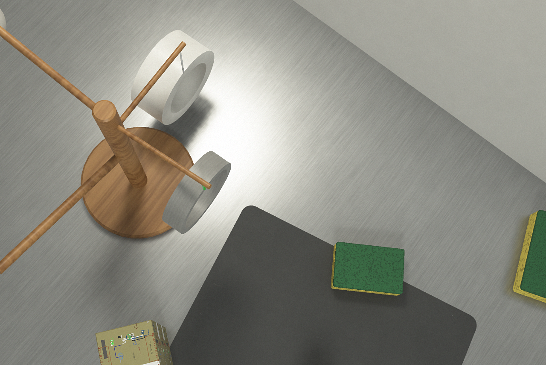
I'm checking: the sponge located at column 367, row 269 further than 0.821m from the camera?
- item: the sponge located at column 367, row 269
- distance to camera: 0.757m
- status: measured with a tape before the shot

No.

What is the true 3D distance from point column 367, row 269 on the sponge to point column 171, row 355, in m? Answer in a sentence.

The Euclidean distance from point column 367, row 269 on the sponge to point column 171, row 355 measures 0.245m.

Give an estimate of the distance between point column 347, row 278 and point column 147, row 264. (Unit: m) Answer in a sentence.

The segment joining point column 347, row 278 and point column 147, row 264 has a length of 0.234m.

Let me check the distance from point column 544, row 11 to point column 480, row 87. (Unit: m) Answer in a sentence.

Measured point to point, point column 544, row 11 and point column 480, row 87 are 0.165m apart.

